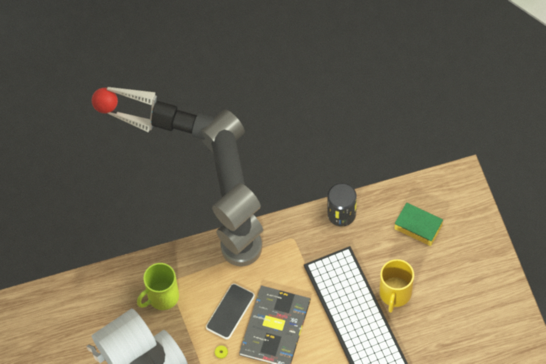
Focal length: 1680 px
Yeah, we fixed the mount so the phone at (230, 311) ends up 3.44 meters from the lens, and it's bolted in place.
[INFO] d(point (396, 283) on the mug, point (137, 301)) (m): 0.53
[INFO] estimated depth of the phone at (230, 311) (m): 3.44
